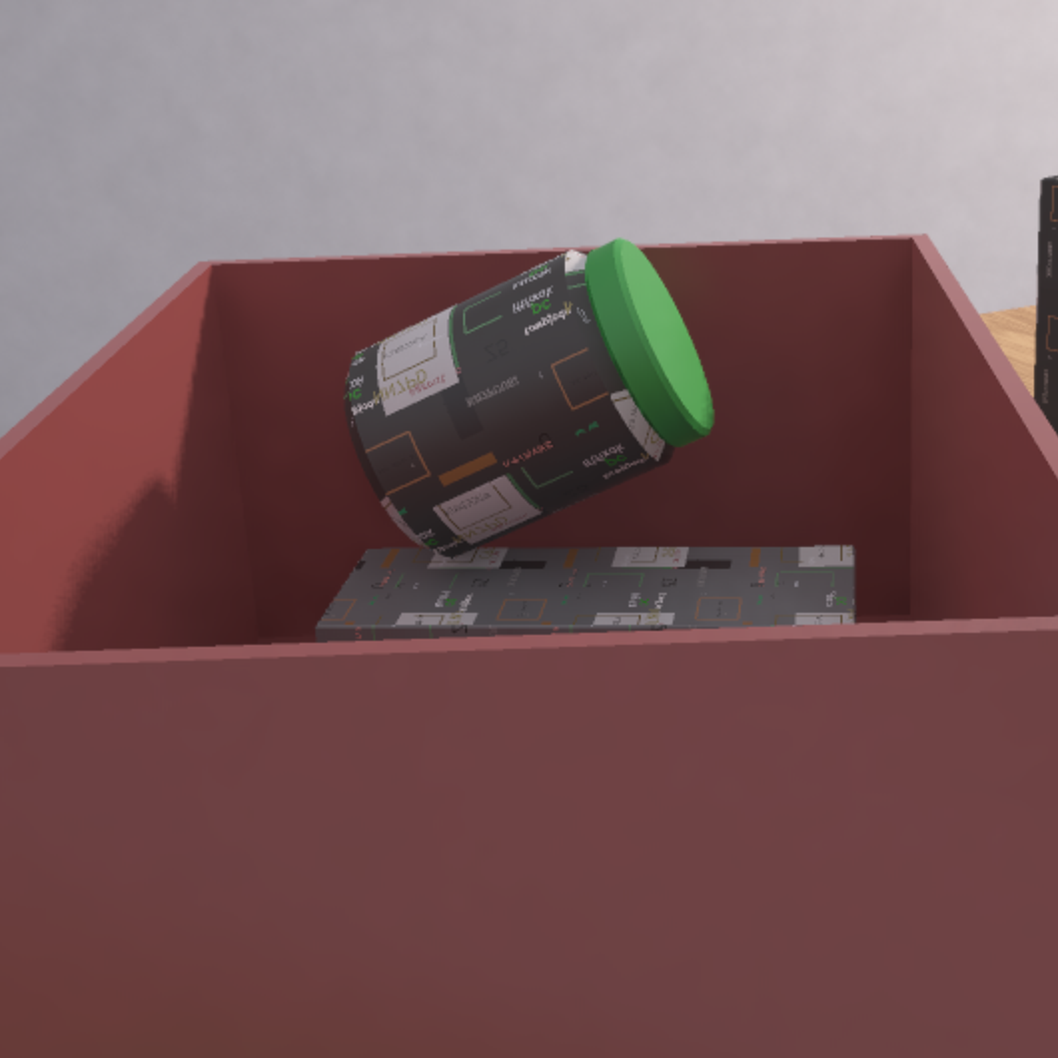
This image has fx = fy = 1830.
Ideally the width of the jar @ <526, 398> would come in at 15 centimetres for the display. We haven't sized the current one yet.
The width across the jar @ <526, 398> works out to 8.3 centimetres.
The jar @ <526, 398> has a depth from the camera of 64.4 centimetres.
